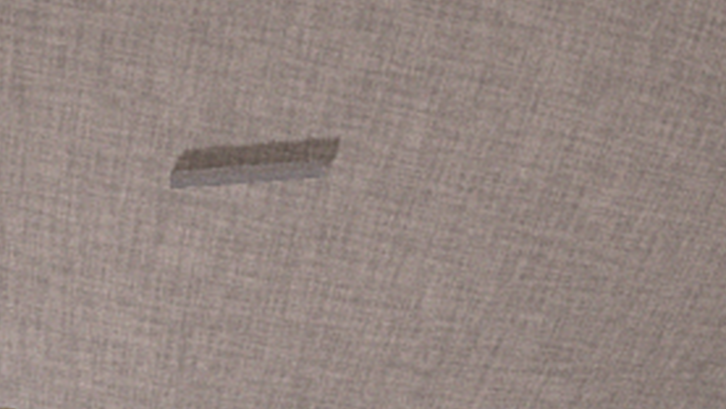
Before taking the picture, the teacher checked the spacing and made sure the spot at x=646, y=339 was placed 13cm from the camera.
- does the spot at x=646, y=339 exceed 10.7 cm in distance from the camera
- Yes.
